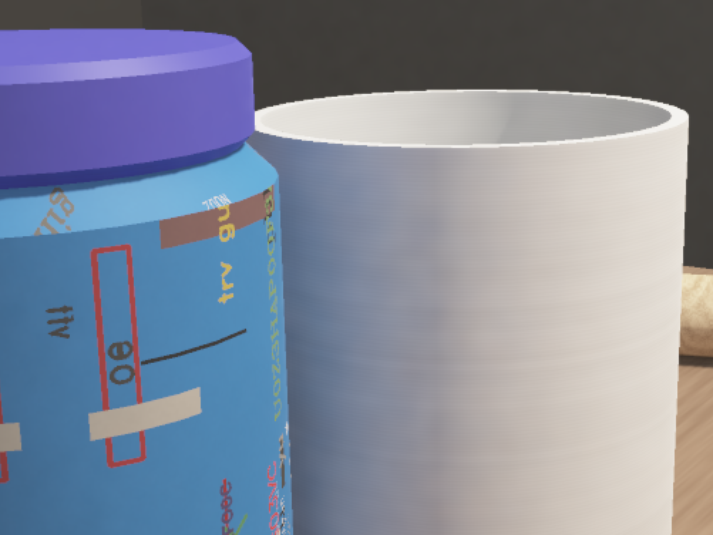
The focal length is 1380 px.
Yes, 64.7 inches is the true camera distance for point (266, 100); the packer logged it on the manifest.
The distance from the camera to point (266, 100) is 64.7 inches.
